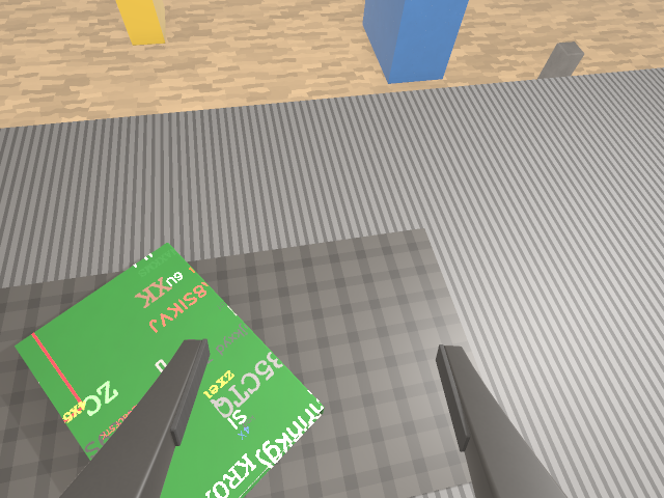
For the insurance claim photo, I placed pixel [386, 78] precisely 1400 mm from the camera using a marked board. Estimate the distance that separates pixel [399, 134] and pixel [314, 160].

82 mm

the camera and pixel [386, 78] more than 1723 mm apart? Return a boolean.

False

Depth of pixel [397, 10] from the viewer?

1220 mm

